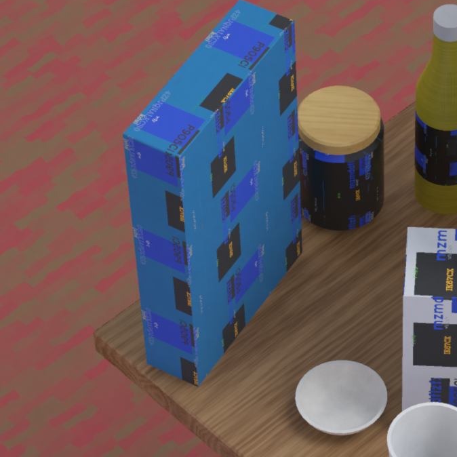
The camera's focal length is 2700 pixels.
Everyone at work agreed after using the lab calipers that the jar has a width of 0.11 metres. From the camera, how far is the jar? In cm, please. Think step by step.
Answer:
Physical size = 11.0 cm (given)
Edges: (299, 158), (384, 158)
Size in pixels = 384 - 299 = 85 px
Distance = focal length × physical size / size in pixels = 2700 × 11.0 / 85 = 349.4 cm
